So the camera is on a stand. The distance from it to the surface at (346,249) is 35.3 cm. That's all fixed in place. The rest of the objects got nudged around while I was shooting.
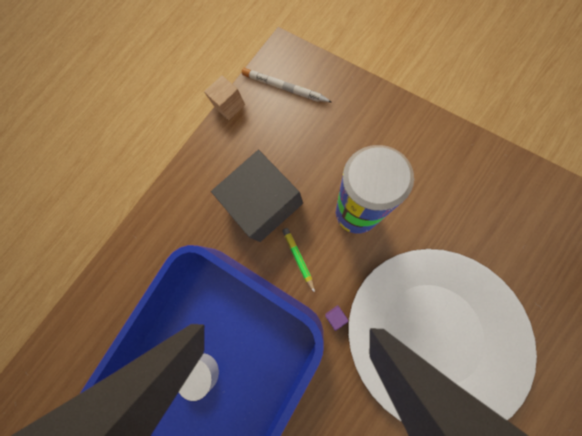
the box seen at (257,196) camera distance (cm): 32.4
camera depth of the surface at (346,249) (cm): 35.3
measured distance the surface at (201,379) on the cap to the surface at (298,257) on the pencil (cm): 19.5
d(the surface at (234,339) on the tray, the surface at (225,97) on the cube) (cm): 35
